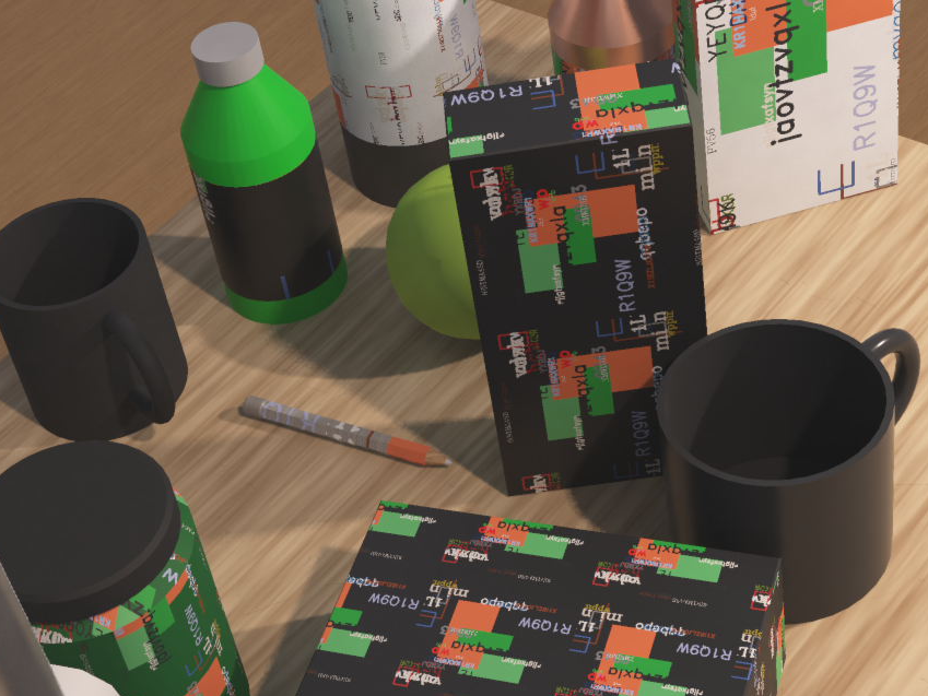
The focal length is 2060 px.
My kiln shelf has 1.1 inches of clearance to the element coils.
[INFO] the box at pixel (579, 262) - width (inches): 3.5
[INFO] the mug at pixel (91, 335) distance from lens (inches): 35.3
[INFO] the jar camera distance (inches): 28.3
